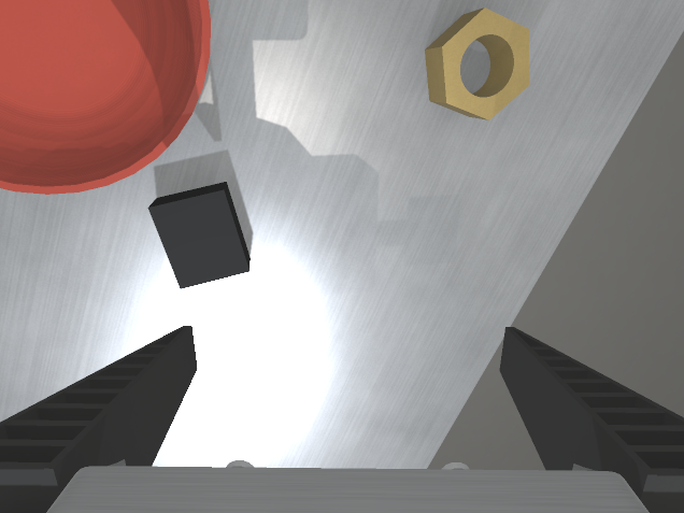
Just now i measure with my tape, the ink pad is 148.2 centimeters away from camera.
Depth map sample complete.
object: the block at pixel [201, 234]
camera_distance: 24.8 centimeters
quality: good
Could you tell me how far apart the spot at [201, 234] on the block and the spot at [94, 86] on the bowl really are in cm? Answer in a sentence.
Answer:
The distance from the spot at [201, 234] on the block to the spot at [94, 86] on the bowl is 9.4 centimeters.
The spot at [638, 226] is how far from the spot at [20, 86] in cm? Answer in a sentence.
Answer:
In the real scene, the spot at [20, 86] and the spot at [638, 226] are separated by 169.2 centimeters, point to point.
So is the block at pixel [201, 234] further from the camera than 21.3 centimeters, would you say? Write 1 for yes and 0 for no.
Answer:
1
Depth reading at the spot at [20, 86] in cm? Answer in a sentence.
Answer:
Along the camera's viewing axis, the spot at [20, 86] is 22 centimeters out.
